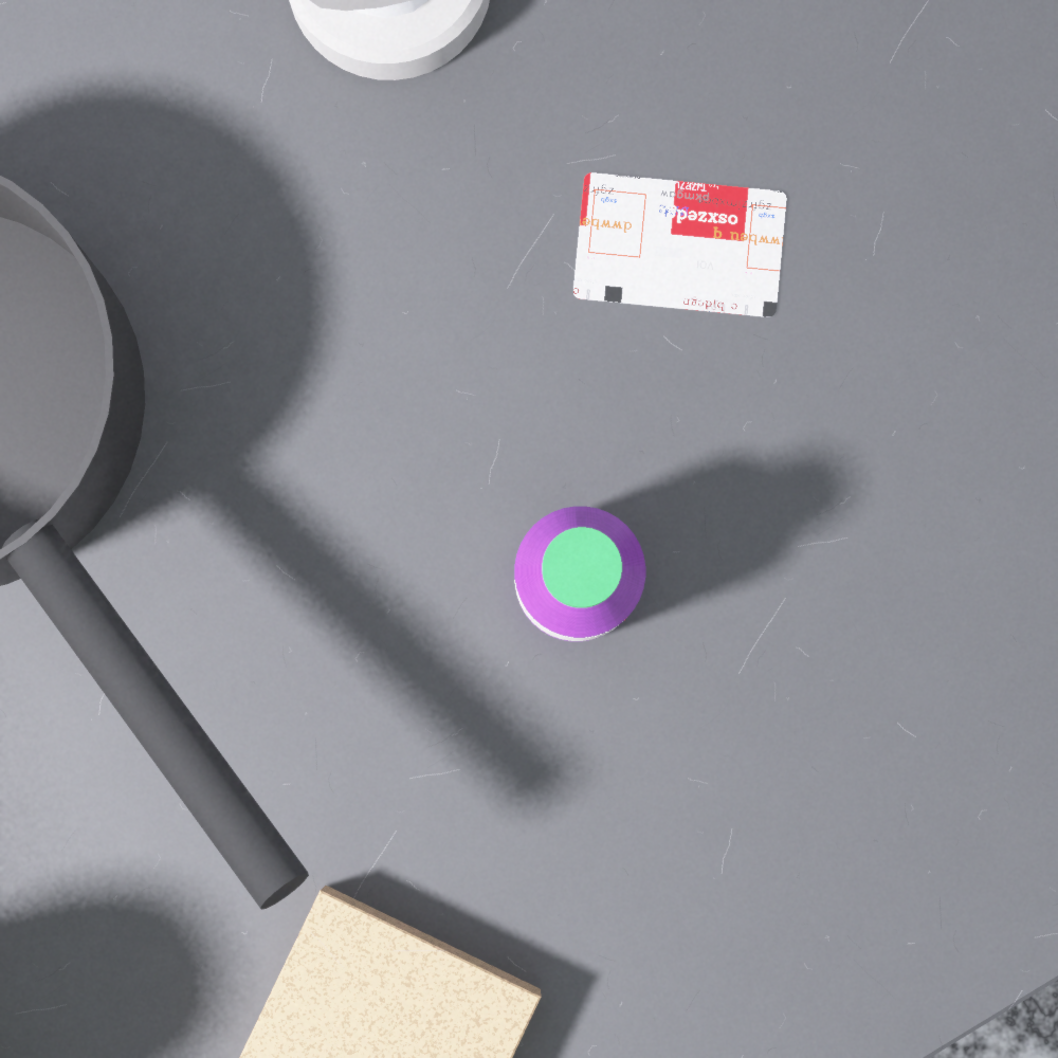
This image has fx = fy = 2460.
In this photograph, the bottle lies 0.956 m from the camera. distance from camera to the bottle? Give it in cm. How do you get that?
Depth = 95.6 cm (as stated)
No estimate is needed, so the answer is 95.6 cm.
